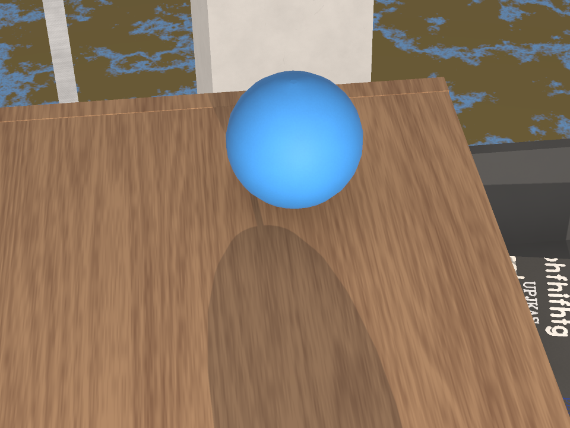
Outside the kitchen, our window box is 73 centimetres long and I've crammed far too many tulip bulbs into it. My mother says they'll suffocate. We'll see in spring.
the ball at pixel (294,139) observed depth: 54.1 centimetres
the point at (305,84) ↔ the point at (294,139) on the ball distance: 3 centimetres
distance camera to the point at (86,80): 267.2 centimetres
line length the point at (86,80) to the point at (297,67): 89.9 centimetres
